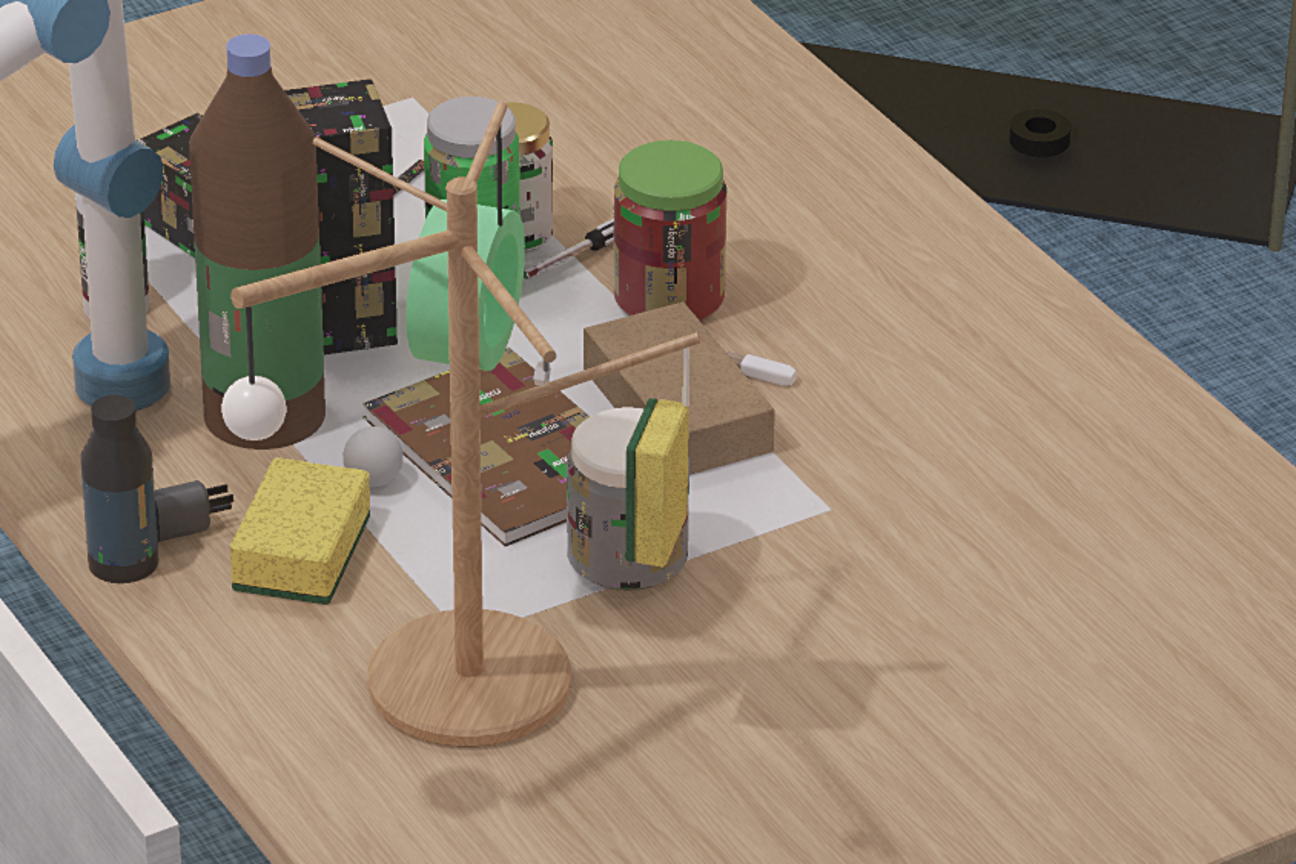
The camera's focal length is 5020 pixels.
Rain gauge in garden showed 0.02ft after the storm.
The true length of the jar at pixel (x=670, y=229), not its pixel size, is 0.4ft.
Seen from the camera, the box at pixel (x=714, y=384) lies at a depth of 11.8ft.
